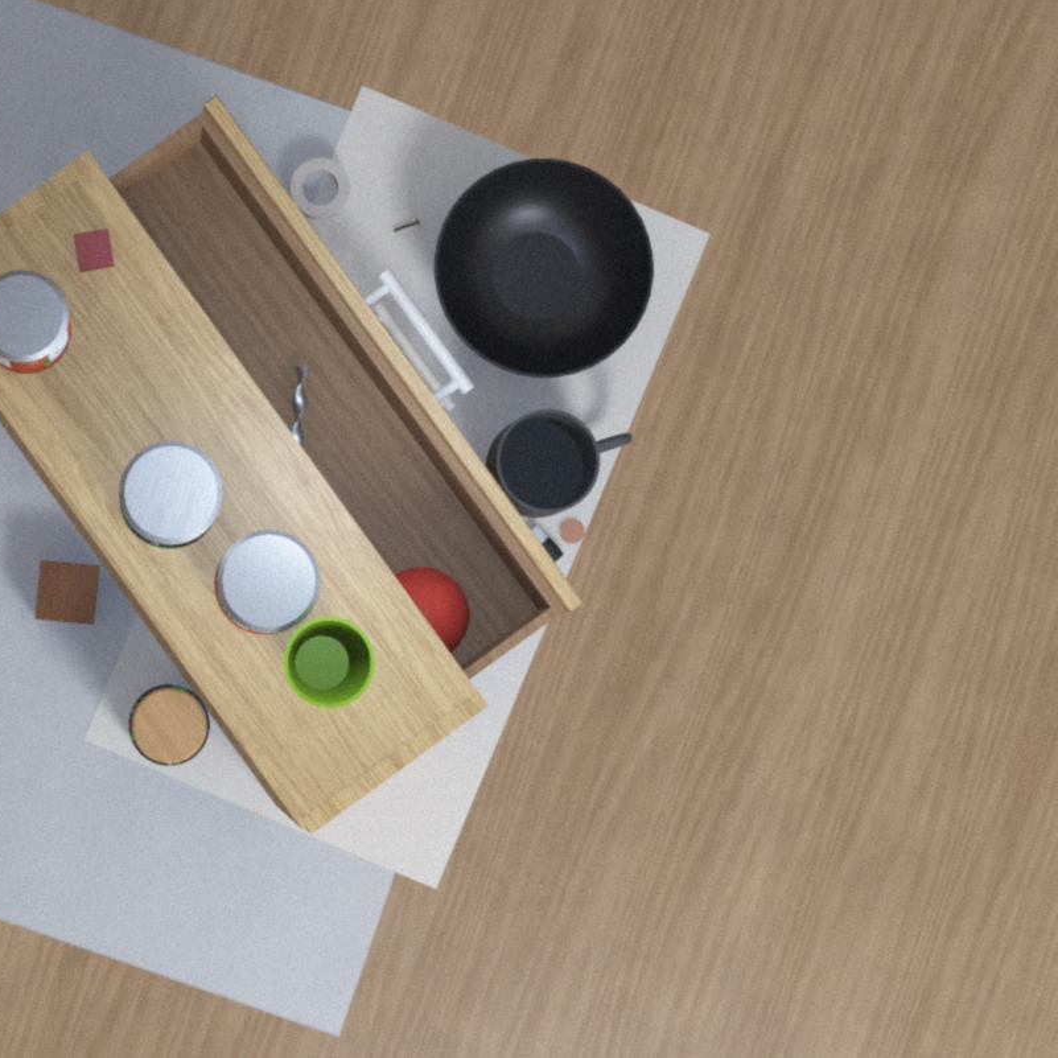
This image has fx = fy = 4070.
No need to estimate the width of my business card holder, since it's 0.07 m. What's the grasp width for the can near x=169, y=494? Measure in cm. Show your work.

Depth ≈ 290.7 cm
Edge pixels: (119, 495), (221, 495)
Size in pixels = 221 - 119 = 102 px
Real size = depth · size in pixels / focal length = 290.7 · 102 / 4070 = 7.3 cm
